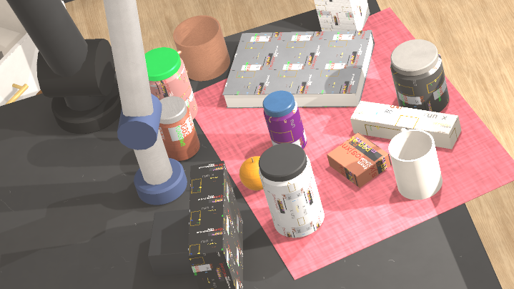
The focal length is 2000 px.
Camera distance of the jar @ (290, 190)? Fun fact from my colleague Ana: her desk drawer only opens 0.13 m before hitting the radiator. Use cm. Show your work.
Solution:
Real size: about 8.5 cm
Opposite edges: (266, 197), (315, 183)
Apparent size = sqrt((315 - 266)^2 + (197 - 183)^2) = 51 px
Depth = focal length * real size / apparent size = 2000 * 8.5 / 51 = 333.3 cm
